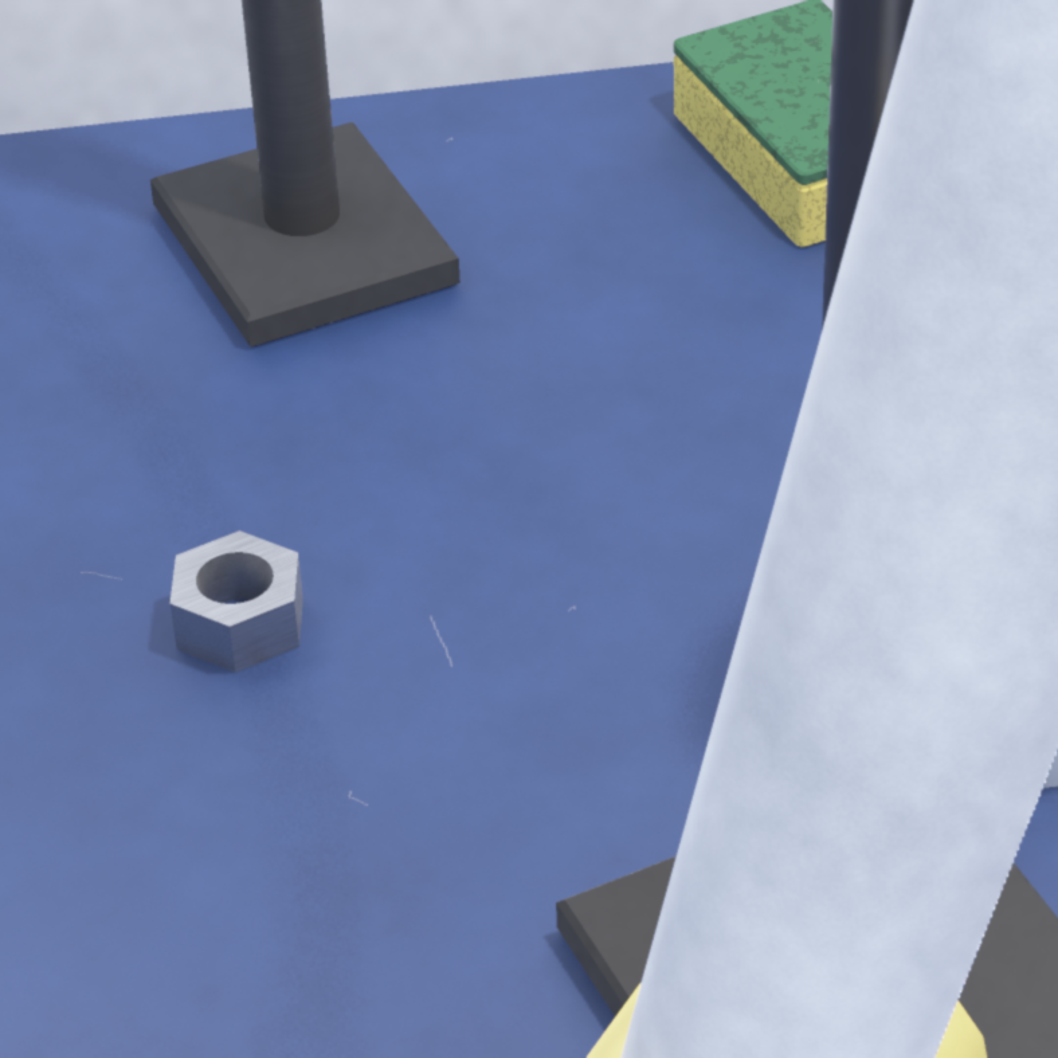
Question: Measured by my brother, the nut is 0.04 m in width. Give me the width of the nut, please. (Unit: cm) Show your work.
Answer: True span = 4.0 cm (given)
Answer: 4.0 cm
